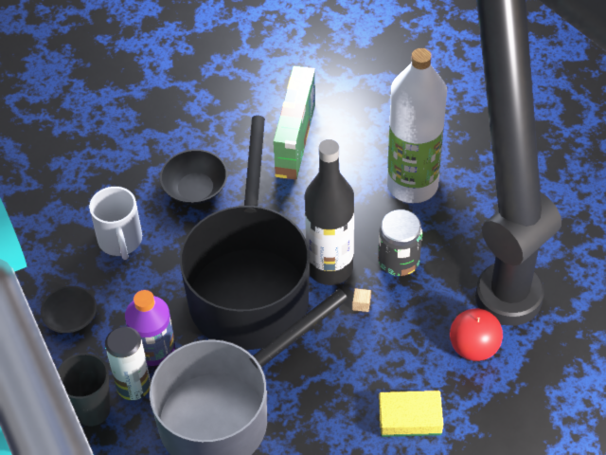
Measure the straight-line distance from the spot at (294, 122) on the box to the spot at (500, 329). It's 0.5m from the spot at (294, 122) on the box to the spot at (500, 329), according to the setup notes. 0.5m
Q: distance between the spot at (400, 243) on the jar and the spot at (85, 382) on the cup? roughly 0.53m
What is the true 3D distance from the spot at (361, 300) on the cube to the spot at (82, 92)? roughly 0.68m
